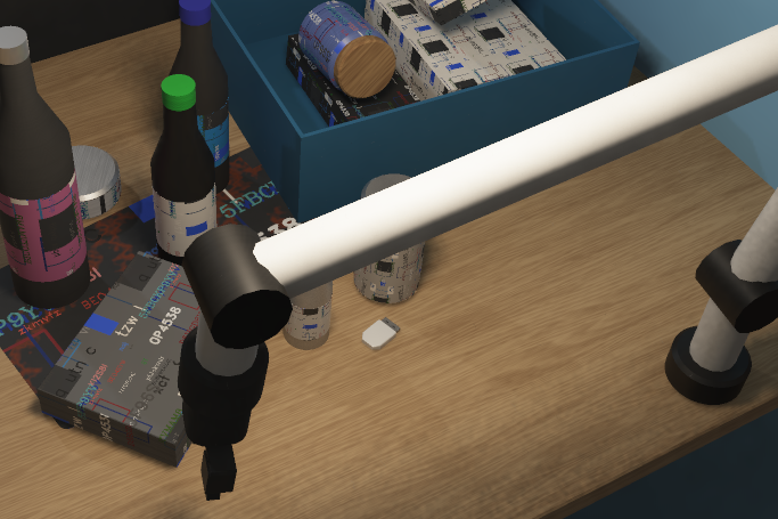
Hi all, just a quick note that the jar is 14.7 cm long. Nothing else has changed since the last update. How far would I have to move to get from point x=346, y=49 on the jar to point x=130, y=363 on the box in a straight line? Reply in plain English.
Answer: 50.2 cm
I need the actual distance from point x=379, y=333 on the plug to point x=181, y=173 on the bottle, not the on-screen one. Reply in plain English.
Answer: Straight line: 30.2 cm.
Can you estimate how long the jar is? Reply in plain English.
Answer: From what you told me, 14.7 cm.
